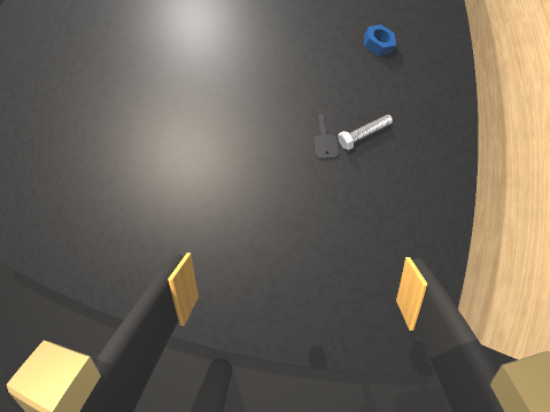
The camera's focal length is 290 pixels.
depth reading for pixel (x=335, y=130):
32cm.
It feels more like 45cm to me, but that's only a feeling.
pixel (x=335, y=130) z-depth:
32cm.
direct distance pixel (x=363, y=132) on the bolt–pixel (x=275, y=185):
11cm.
